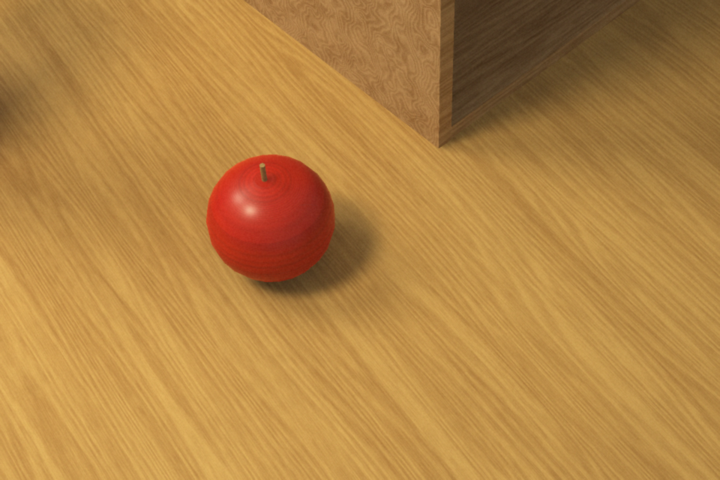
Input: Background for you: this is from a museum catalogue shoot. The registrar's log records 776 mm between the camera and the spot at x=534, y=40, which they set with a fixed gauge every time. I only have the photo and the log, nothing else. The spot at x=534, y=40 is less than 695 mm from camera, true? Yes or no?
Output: no
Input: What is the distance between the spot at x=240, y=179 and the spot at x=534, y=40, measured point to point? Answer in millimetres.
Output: 244 mm
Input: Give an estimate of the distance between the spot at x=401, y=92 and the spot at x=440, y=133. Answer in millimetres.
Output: 36 mm
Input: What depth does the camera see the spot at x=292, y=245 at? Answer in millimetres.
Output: 637 mm
